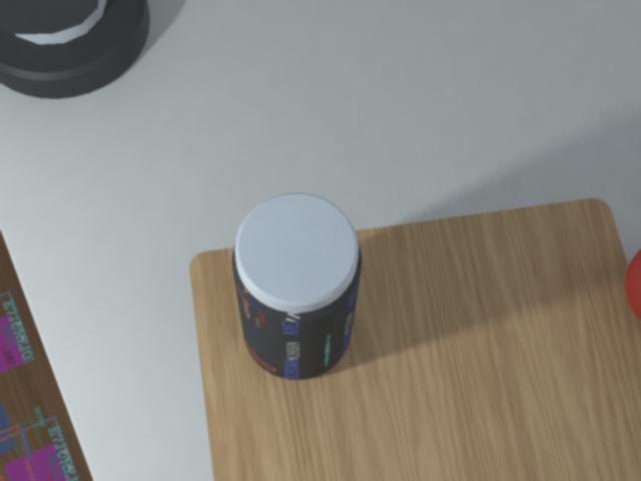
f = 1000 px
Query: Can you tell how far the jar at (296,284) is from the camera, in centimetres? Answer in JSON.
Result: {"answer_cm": 56}
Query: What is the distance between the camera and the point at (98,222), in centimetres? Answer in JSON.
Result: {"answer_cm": 74}
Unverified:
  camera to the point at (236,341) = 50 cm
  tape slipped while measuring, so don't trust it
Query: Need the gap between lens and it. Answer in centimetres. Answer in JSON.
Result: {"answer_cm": 70}
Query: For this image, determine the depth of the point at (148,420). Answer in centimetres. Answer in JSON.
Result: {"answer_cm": 68}
